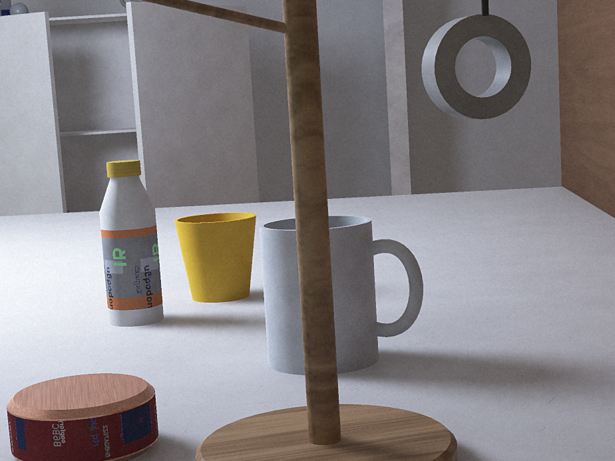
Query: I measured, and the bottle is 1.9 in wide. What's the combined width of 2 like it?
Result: 3.8 in
